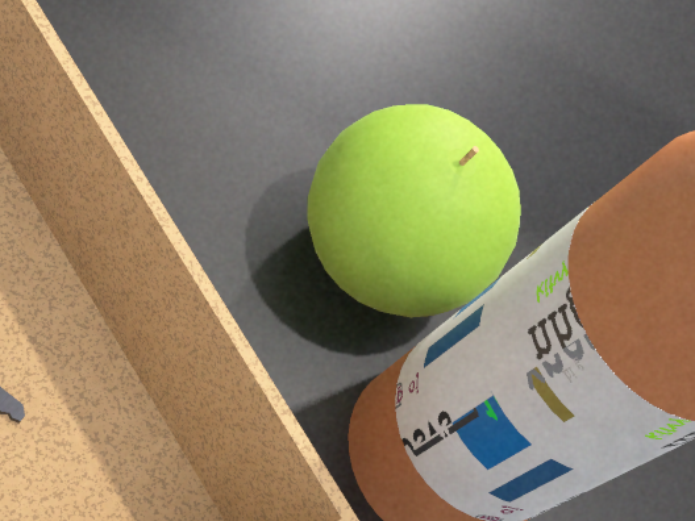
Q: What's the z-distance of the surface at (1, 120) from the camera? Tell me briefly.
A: The surface at (1, 120) sits 0.46 m from the camera.
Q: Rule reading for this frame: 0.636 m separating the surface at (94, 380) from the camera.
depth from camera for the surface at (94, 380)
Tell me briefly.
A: The surface at (94, 380) is at a depth of 0.636 m.
